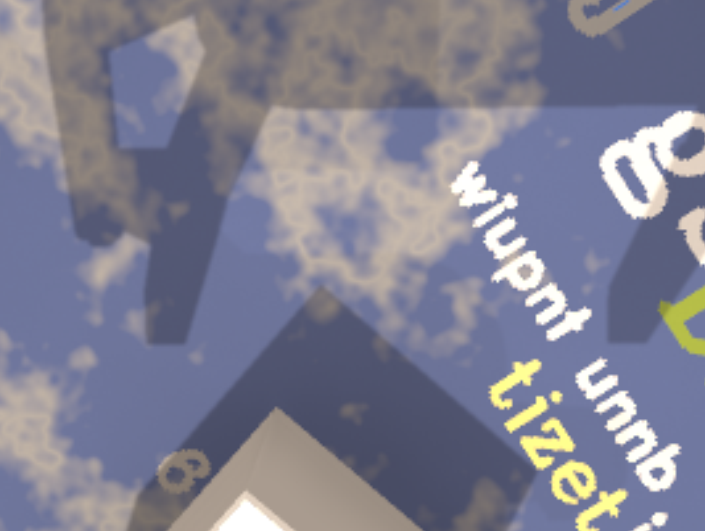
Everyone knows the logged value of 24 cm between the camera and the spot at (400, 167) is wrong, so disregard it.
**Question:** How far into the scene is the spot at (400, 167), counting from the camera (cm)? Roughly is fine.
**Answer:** 19 cm

